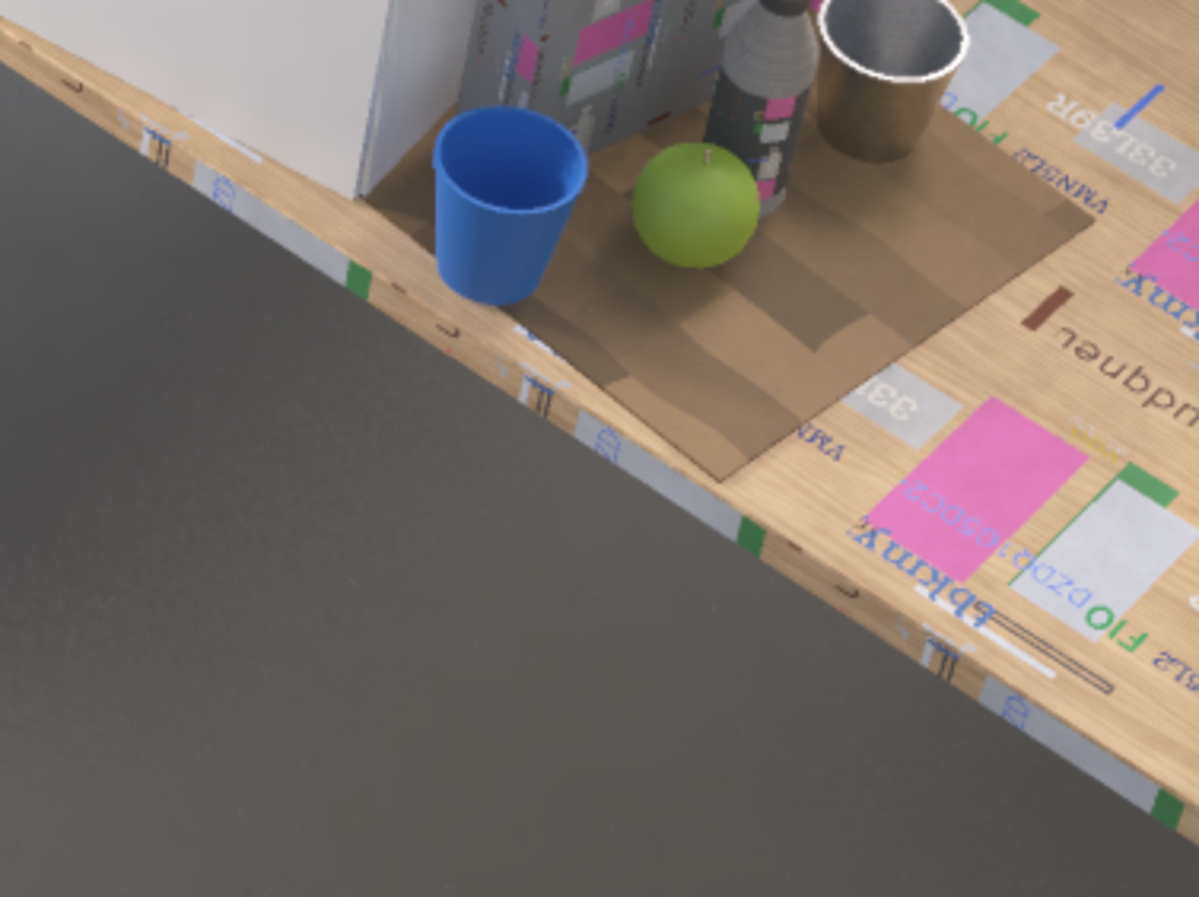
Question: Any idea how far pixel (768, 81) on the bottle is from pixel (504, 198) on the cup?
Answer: 0.17 meters

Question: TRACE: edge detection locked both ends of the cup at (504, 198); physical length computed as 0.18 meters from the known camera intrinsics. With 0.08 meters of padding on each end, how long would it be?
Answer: 0.34 meters

